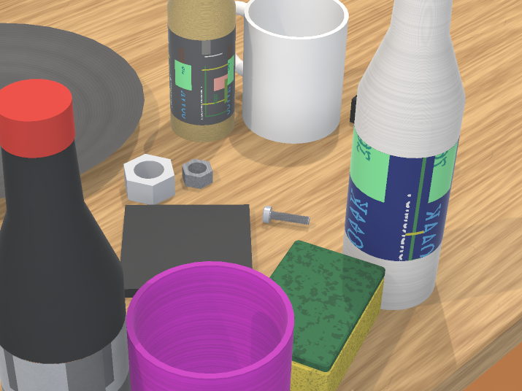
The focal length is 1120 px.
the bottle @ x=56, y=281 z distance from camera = 18.3 in.
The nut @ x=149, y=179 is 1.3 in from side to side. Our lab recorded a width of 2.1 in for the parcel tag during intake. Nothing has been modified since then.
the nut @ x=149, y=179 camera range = 30 in.
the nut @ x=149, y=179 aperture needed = 1.3 in.
